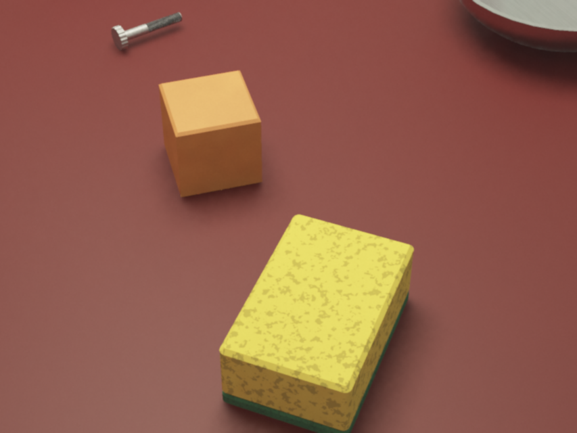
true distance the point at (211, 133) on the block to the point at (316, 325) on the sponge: 13 centimetres
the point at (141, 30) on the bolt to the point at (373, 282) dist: 26 centimetres
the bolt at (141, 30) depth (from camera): 70 centimetres
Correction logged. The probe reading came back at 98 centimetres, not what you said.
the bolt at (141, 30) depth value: 98 centimetres
